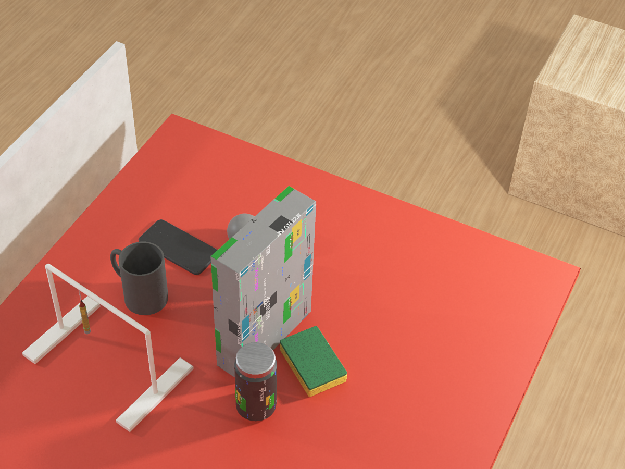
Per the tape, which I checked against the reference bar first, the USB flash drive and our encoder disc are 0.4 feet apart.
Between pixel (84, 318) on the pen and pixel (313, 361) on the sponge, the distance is 1.3 feet.
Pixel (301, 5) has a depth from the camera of 12.7 feet.
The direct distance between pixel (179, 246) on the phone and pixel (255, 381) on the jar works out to 1.4 feet.
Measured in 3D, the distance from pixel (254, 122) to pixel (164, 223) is 4.6 feet.
